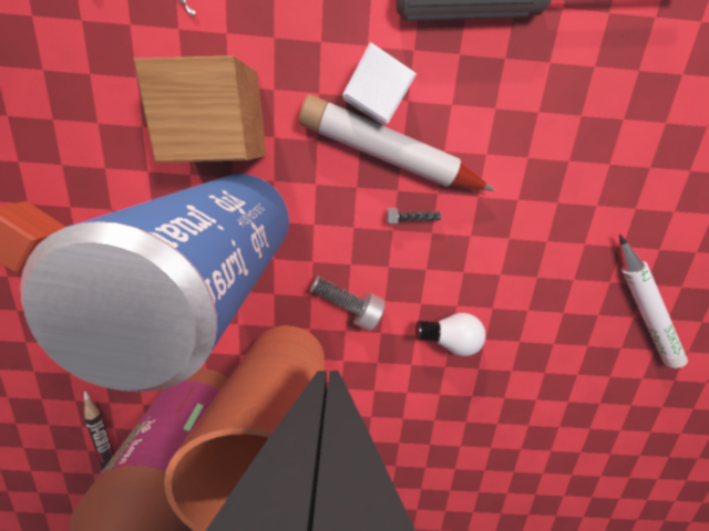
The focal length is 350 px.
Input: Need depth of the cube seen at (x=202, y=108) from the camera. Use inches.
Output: approx. 6.3 inches
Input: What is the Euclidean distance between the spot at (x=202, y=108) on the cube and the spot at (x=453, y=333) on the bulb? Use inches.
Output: approx. 7.3 inches
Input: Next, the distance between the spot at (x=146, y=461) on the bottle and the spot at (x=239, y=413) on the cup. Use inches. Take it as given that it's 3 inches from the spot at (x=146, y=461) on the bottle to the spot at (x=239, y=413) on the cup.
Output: 3 inches
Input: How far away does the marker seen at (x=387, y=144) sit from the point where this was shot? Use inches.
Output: approx. 7.6 inches
